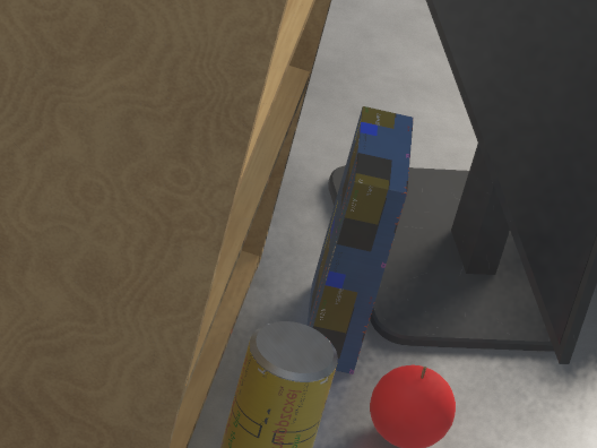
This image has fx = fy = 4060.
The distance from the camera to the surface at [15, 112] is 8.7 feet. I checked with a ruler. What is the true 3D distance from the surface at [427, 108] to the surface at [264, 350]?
1.8 feet

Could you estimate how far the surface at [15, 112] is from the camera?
8.7 feet

